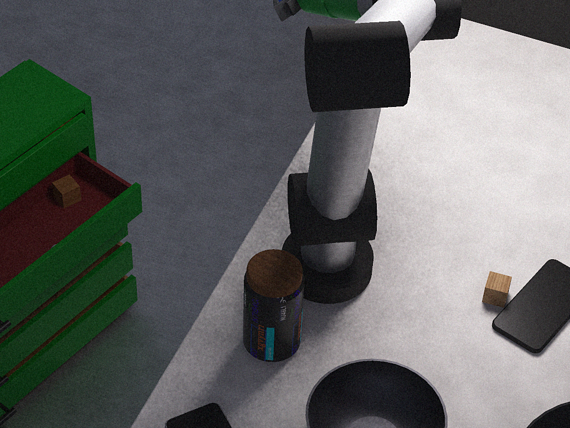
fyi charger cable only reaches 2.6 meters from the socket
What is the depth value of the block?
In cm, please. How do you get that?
Actual size ≈ 2.9 cm
Edges: (485, 286), (507, 292)
Apparent size = √((507 − 485)² + (292 − 286)²) = 23 px
Focal length ≈ 1410 px
Distance = focal length × actual size ÷ apparent size = 1410 × 2.9 ÷ 23 = 177.8 cm
